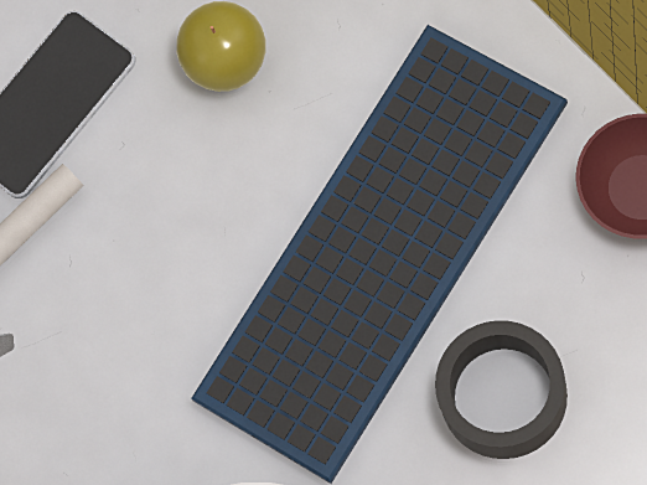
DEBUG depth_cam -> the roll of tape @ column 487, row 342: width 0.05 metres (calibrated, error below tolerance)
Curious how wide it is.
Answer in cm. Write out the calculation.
Actual size = 5.0 cm (given)
There's nothing to calculate: the width is 5.0 cm.
